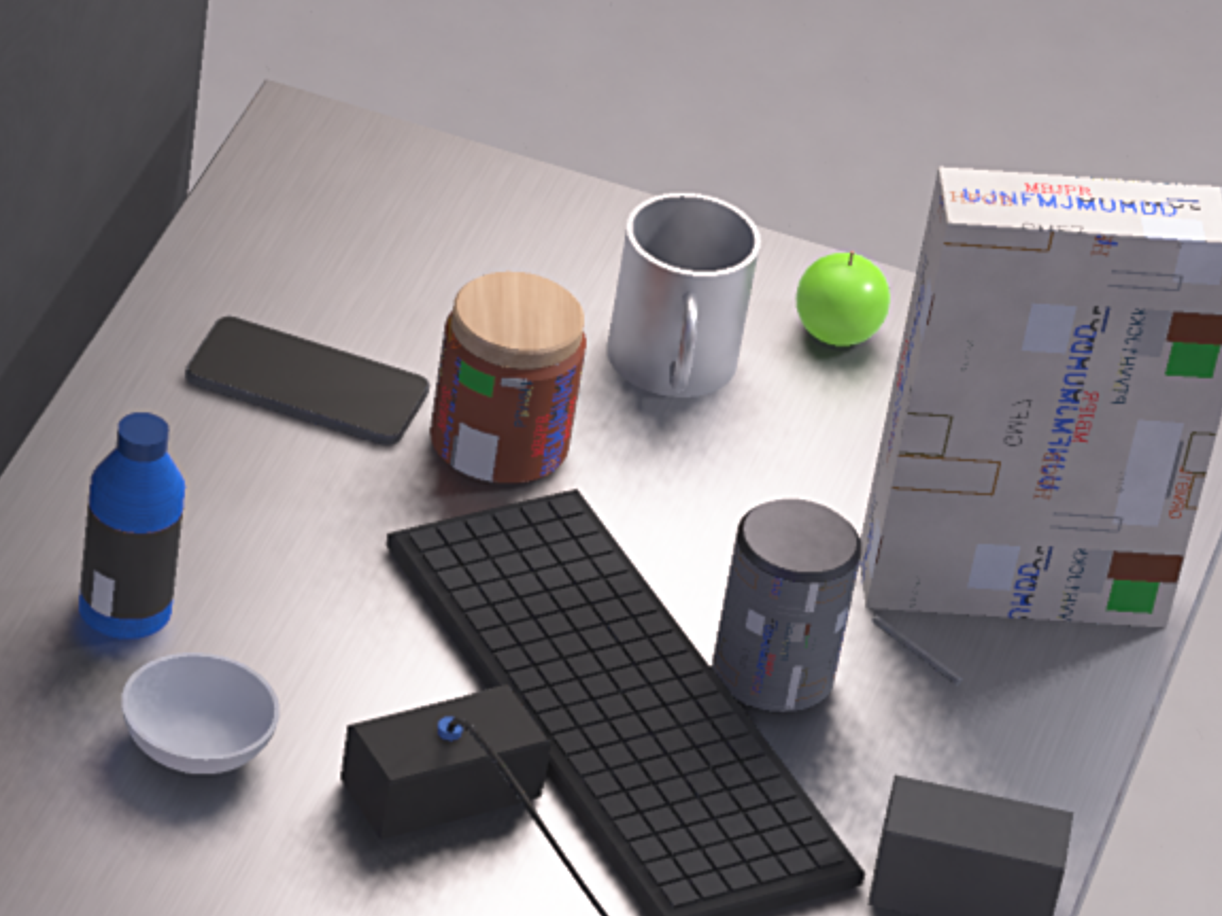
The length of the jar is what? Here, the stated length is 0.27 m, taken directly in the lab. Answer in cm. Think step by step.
Actual size = 27.0 cm (as stated)
Answer: 27.0 cm
